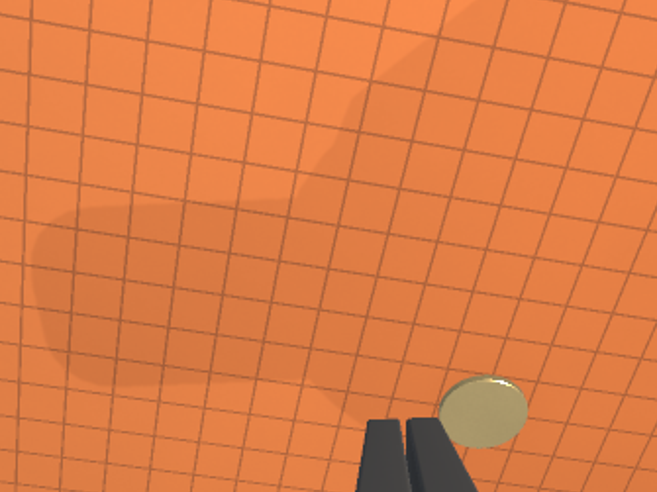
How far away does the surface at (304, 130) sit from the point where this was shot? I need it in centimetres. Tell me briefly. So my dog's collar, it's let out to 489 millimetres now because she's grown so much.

It's about 16.1 centimeters away.

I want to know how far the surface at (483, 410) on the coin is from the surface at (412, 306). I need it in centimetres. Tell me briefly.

Around 3 centimeters.

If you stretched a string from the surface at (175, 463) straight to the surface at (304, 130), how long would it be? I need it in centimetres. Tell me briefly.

Around 8.5 centimeters.

